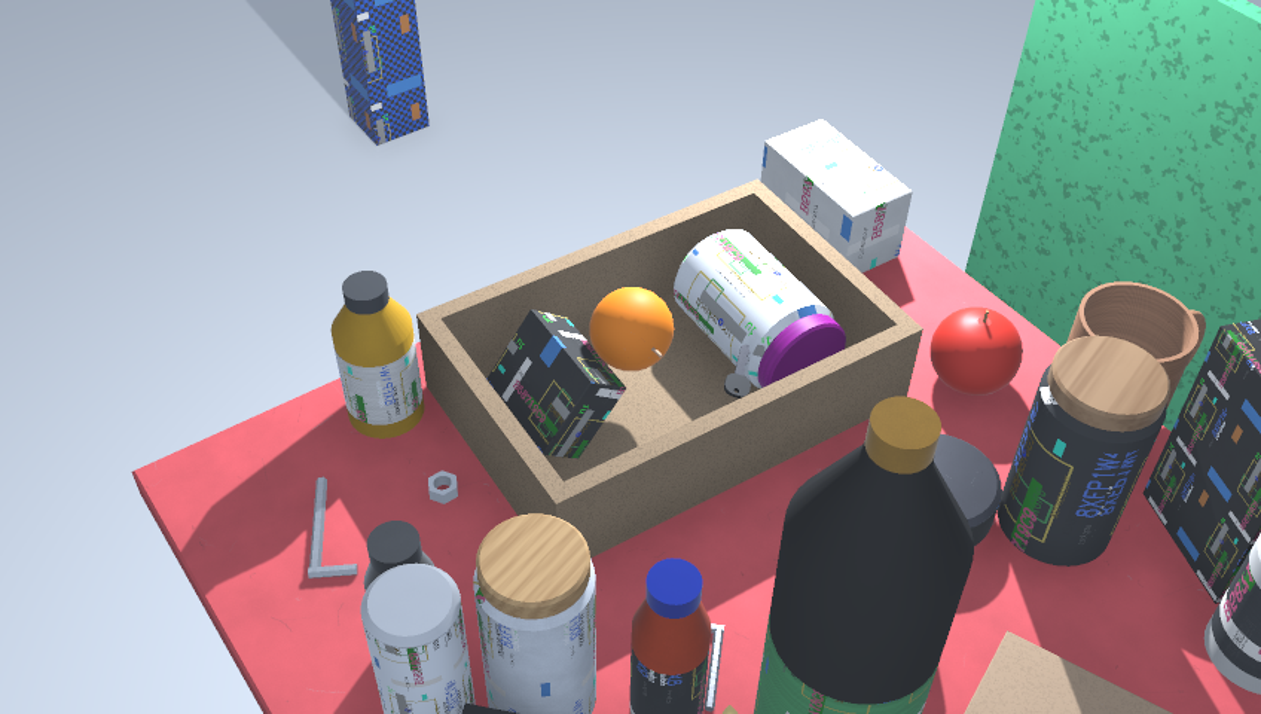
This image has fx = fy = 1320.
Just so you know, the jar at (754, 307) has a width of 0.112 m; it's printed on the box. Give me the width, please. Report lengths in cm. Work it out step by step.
True size = 11.2 cm (as stated)
No estimate is needed, so the answer is 11.2 cm.
